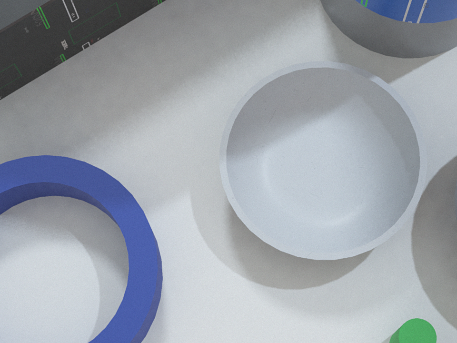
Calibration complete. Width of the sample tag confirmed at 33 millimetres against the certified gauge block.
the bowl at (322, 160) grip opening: 89 millimetres
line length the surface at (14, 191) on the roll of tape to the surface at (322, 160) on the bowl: 138 millimetres
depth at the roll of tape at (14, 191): 448 millimetres
